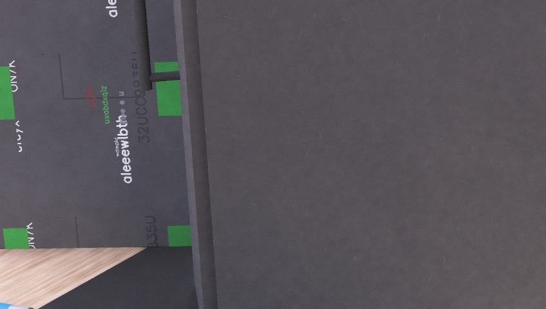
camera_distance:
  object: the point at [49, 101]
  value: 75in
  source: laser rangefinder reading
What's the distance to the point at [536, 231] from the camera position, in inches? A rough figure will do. ~58in
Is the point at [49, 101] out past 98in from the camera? no
